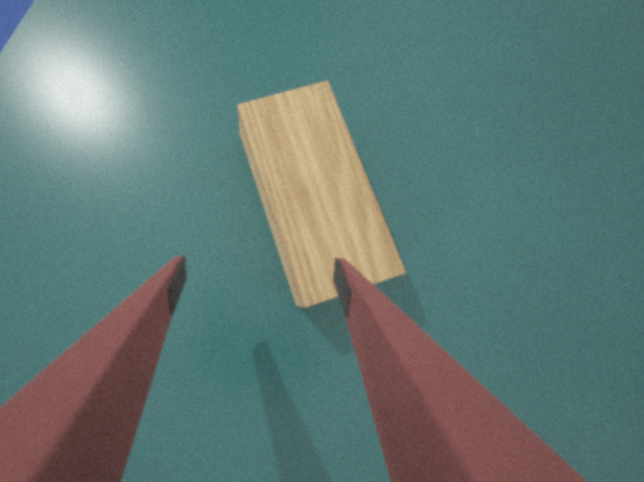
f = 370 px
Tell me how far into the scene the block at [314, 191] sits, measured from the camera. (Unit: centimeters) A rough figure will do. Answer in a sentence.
That's 17 centimetres.

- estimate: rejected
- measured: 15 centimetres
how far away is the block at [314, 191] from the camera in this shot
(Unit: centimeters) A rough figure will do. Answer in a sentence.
That's 15 centimetres.

